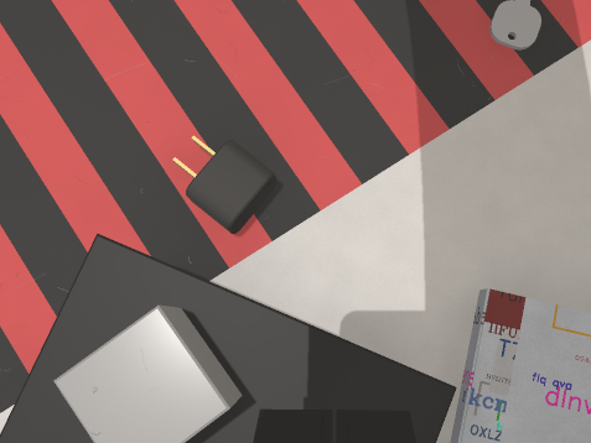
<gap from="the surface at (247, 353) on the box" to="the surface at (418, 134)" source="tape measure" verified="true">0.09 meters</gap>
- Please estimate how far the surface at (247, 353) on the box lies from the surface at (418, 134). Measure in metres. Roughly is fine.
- 0.09 meters
